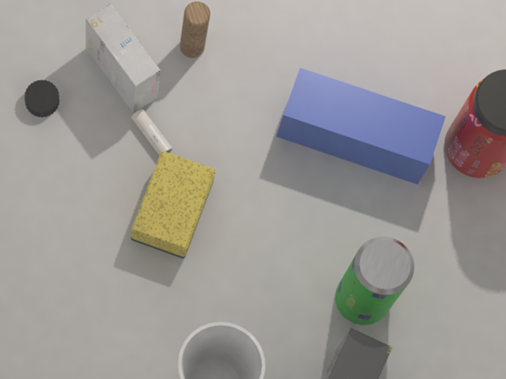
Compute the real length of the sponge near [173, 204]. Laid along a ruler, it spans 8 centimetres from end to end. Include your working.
Actual size ≈ 8.0 cm (your figure)
Answer: 8.0 cm
